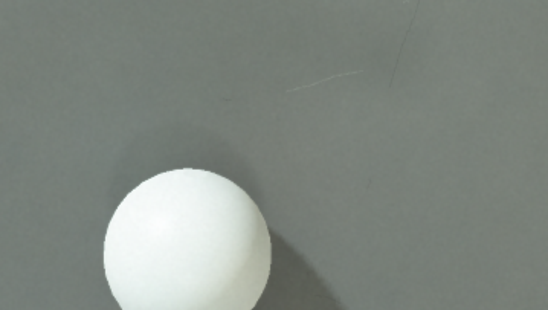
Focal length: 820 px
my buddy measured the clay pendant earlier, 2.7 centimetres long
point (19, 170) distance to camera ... 28.9 centimetres.
